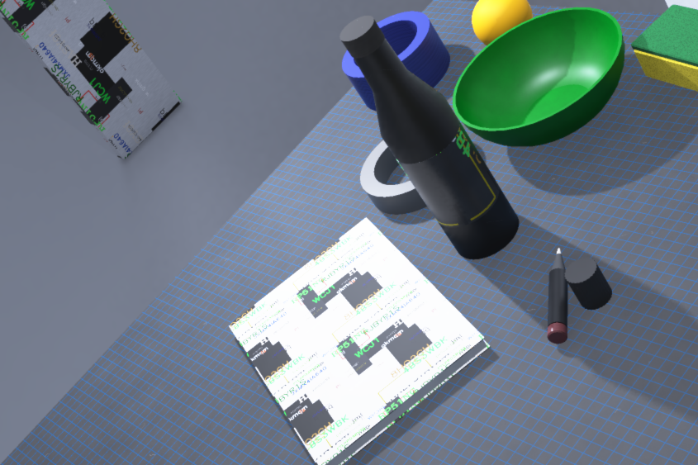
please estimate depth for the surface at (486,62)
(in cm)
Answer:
Estimated at 118.9 centimetres.
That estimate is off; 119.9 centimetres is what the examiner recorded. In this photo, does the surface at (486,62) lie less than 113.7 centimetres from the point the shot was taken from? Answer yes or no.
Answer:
no
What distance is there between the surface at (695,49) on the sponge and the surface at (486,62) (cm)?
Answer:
Straight line: 21.6 centimetres.
